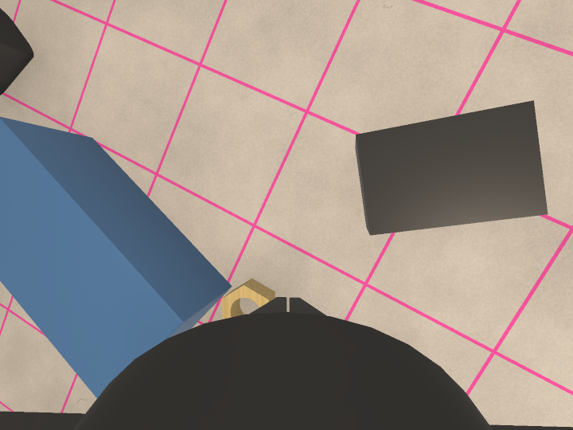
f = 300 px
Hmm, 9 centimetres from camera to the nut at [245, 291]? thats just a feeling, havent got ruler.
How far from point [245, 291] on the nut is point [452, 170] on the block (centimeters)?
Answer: Roughly 8 centimetres
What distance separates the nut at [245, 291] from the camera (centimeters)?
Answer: Roughly 12 centimetres
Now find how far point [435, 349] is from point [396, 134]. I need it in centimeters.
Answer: Roughly 8 centimetres
